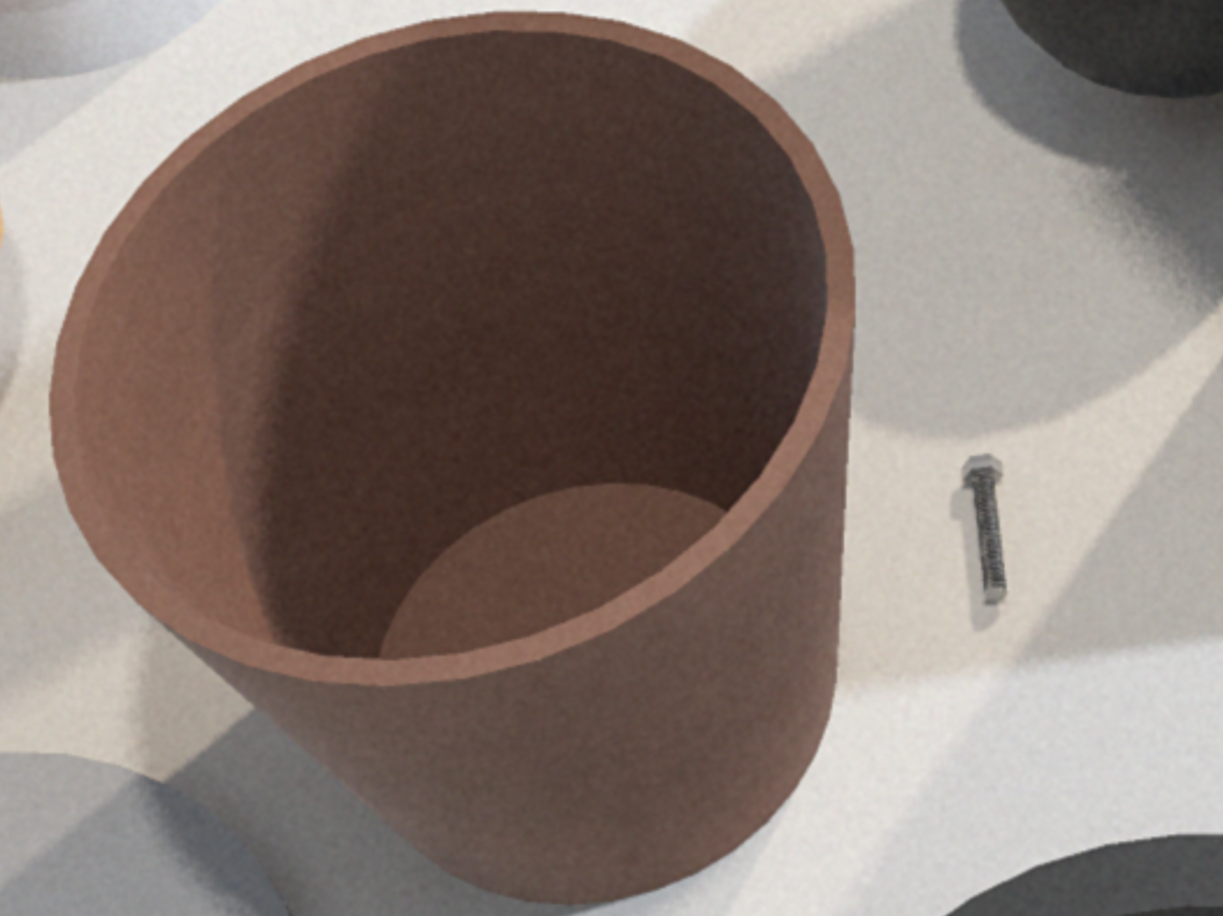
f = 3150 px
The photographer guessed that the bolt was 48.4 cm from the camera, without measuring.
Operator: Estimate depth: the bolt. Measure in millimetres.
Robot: 402 mm, roughly.
